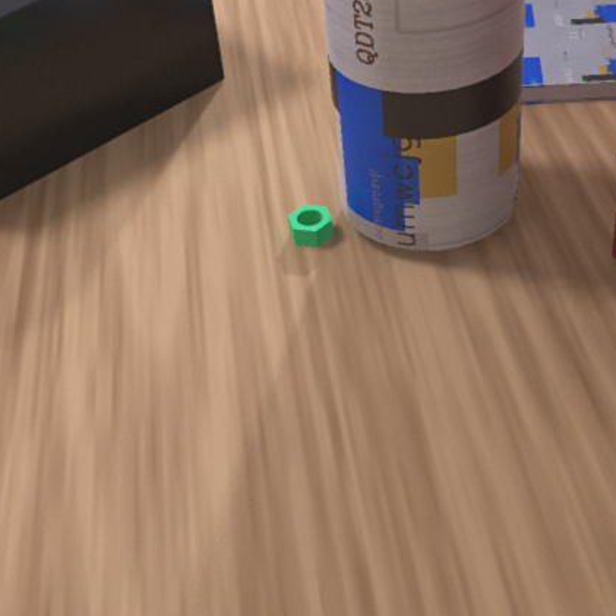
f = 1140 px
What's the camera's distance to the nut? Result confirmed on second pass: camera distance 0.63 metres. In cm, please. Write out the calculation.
Depth = 63.0 cm (from the question)
There's nothing to calculate: the depth is 63.0 cm.
